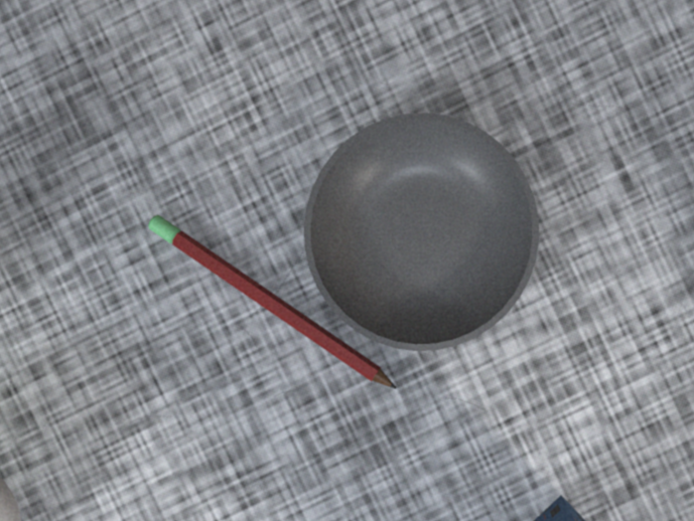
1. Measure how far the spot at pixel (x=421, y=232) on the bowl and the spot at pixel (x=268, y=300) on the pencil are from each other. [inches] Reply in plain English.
Roughly 3 inches in a straight line.
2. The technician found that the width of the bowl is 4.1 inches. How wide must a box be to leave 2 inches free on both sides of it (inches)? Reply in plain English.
Going by the figure you gave, it's 8.1 inches.
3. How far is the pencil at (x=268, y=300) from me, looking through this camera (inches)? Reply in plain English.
That's 17.8 inches.
